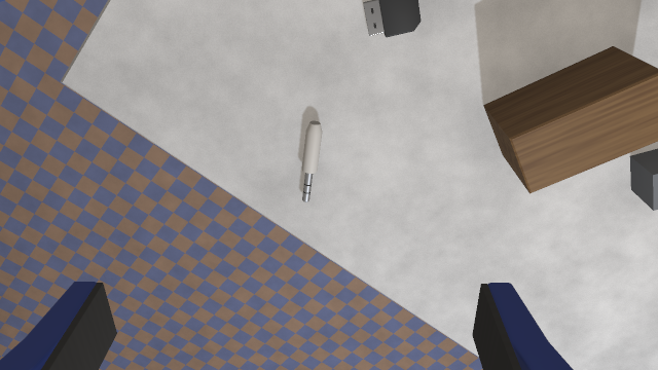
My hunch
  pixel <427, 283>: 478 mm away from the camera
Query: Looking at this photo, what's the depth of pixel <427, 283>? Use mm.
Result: 488
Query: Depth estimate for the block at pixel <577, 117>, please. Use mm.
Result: 336
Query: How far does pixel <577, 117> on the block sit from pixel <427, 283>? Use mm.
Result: 217
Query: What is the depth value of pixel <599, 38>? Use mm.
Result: 377
